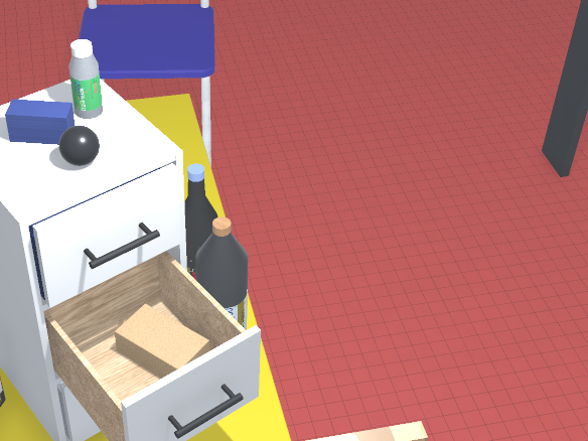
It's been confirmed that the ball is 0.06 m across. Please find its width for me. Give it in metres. 0.06 m
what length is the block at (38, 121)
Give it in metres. approx. 0.11 m
